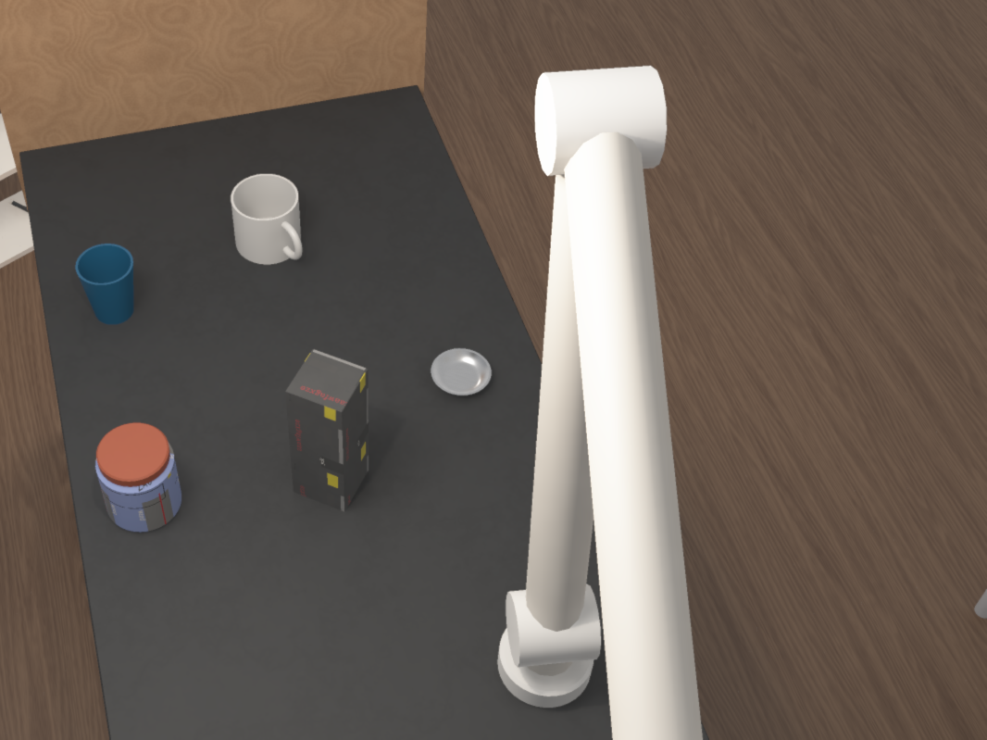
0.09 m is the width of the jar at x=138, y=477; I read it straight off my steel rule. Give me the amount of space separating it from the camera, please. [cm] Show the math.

Real span ≈ 9.0 cm (from the question)
Opposite edges: (100, 485), (176, 469)
Span in the image = sqrt((176 - 100)^2 + (485 - 469)^2) = 78 px
Focal length ≈ 1370 px
Depth = focal length * real span / span in the image = 1370 * 9.0 / 78 = 158.1 cm
